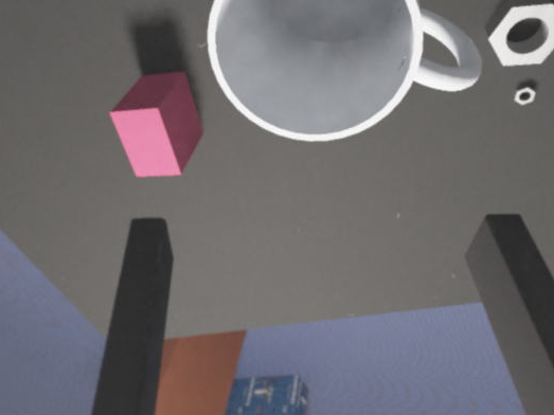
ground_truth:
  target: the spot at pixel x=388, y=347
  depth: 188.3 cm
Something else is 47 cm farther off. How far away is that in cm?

235.3 cm

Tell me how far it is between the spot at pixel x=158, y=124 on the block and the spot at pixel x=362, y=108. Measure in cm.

About 14 cm

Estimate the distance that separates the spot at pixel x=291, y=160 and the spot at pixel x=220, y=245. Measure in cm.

About 12.1 cm

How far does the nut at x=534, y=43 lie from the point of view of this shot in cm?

About 28 cm

